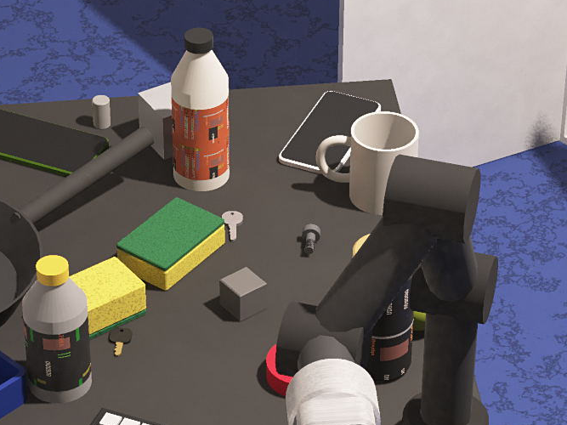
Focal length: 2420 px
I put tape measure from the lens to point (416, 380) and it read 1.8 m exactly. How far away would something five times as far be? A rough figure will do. 9 m
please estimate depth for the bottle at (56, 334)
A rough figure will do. About 1.7 m
